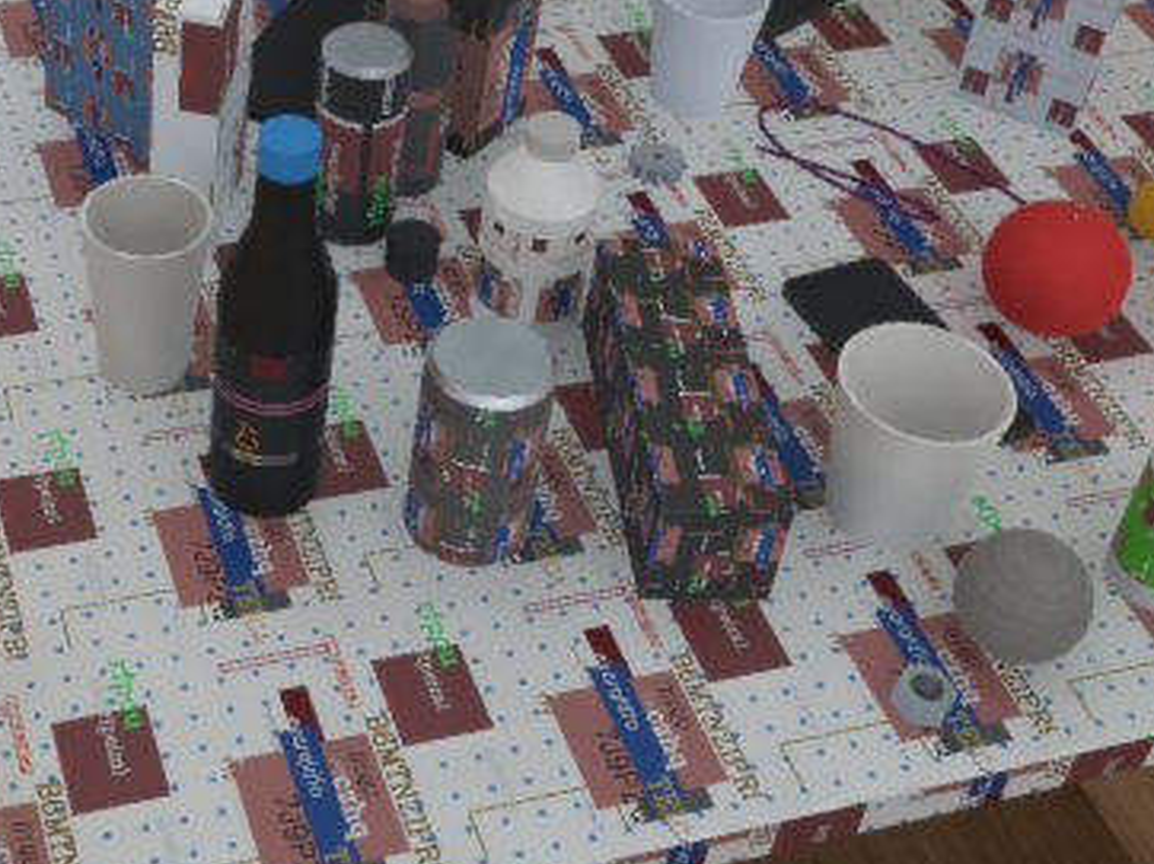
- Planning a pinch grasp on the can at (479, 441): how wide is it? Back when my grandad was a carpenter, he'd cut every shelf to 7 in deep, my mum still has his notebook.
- 2.5 in
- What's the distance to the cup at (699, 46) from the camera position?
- 53.5 in
